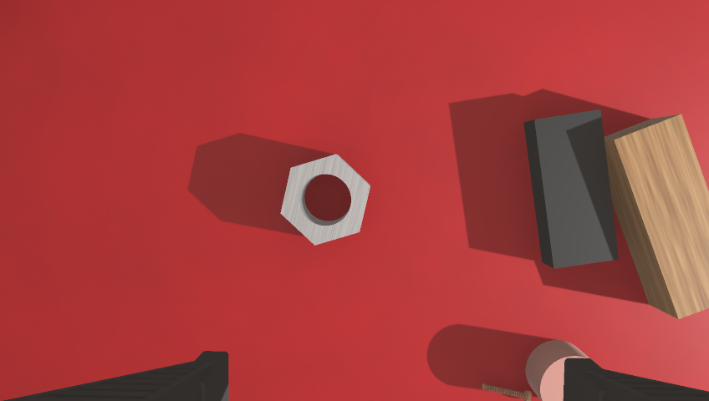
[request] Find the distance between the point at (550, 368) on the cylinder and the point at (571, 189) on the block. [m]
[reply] 0.086 metres
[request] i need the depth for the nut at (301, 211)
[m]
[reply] 0.248 metres
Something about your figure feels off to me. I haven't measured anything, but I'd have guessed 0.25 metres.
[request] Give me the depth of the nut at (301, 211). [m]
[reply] 0.248 metres
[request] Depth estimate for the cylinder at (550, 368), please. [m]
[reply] 0.248 metres
